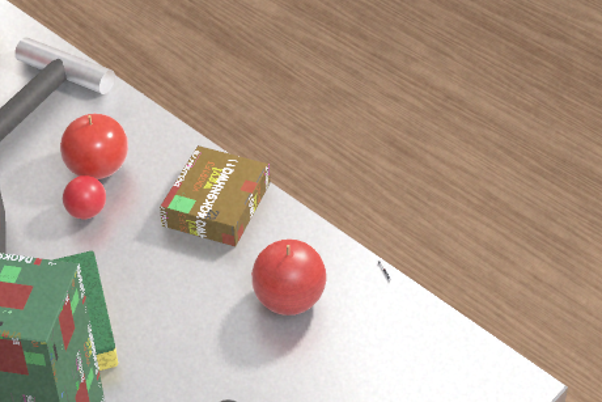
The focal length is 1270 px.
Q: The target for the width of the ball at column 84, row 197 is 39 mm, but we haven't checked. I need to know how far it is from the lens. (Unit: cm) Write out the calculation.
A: Physical size ≈ 3.8 cm
Endpoints: (63, 197), (105, 197)
Size in the image = 105 - 63 = 42 px
Distance = focal length · physical size / size in the image = 1270 · 3.8 / 42 = 114.9 cm
